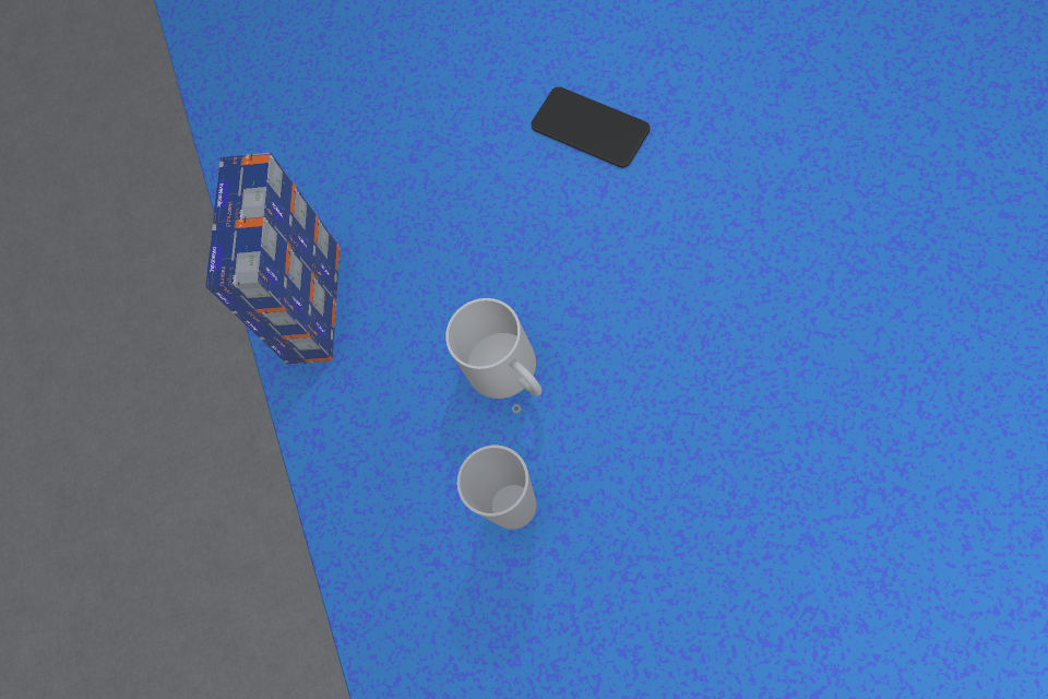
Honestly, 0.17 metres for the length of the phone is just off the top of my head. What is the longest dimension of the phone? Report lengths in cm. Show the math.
Depth ≈ 146.0 cm
Edge pixels: (541, 105), (639, 147)
Apparent span = √((639 − 541)² + (147 − 105)²) = 107 px
Focal length ≈ 1160 px
Real span = depth × apparent span / focal length = 146.0 × 107 / 1160 = 13.5 cm
